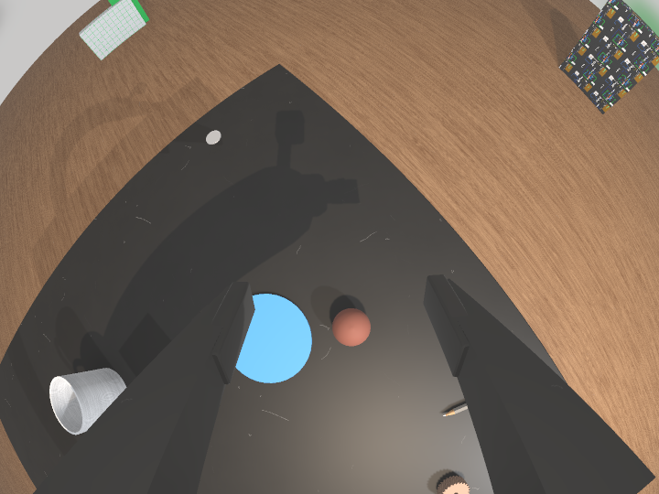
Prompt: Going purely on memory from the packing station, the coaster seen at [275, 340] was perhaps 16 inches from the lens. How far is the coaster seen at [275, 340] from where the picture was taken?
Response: Around 12 inches

